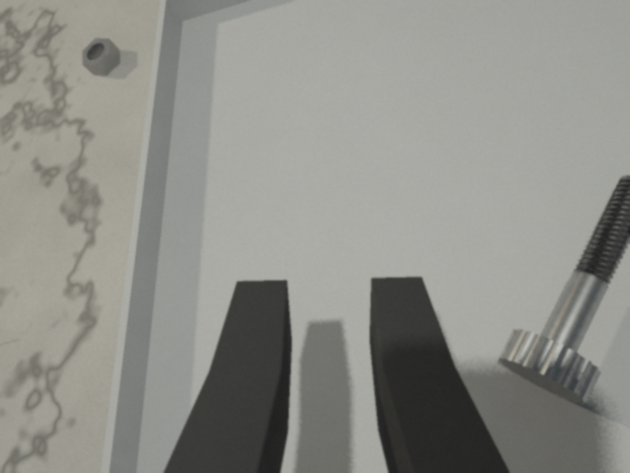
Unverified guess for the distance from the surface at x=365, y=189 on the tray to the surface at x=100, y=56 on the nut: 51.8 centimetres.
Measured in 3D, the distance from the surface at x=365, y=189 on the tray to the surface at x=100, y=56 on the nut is 12.8 centimetres.
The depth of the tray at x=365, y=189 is 17.1 centimetres.
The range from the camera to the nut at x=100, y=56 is 23.1 centimetres.
